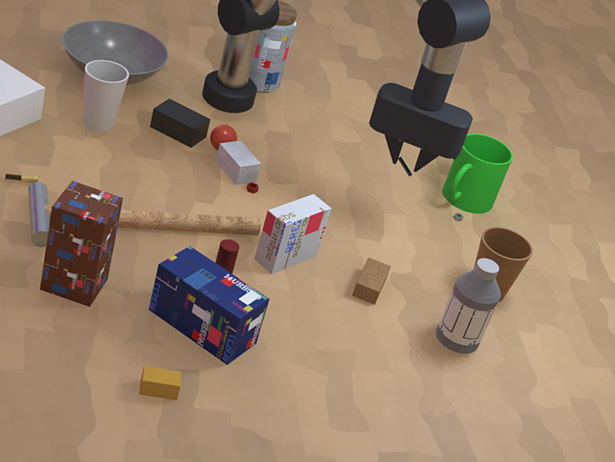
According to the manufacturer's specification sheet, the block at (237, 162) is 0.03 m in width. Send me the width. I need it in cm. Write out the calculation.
Real size = 3.0 cm (from the question)
Answer: 3.0 cm
